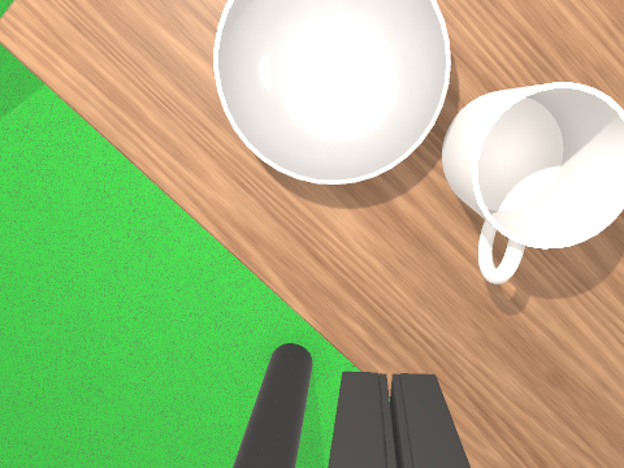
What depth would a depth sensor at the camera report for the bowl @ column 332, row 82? 37.1 centimeters
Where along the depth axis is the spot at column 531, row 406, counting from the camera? 42 centimeters
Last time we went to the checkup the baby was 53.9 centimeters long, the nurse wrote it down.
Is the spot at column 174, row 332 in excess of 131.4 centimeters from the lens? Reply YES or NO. NO
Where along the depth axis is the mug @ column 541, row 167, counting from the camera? 37.2 centimeters
